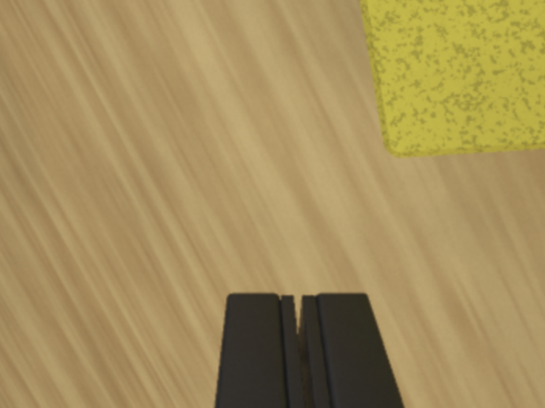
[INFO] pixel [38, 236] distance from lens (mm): 249
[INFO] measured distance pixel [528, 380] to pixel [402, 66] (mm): 107
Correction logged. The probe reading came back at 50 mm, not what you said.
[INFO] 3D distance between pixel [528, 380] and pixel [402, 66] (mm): 50
